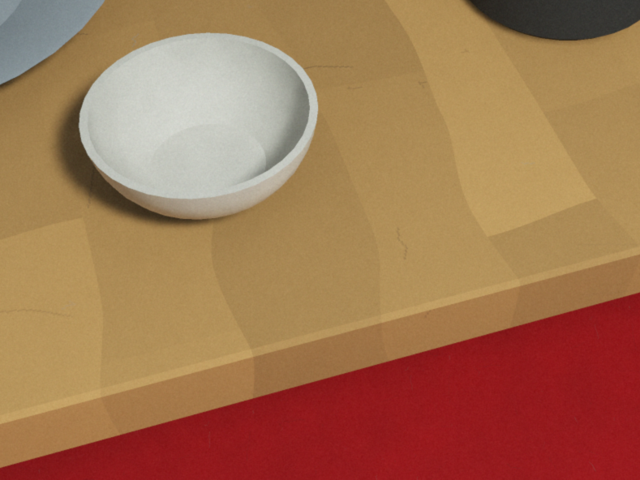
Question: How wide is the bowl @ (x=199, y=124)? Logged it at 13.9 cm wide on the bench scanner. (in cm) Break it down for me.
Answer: Physical size = 13.9 cm (given)
There's nothing to calculate: the width is 13.9 cm.
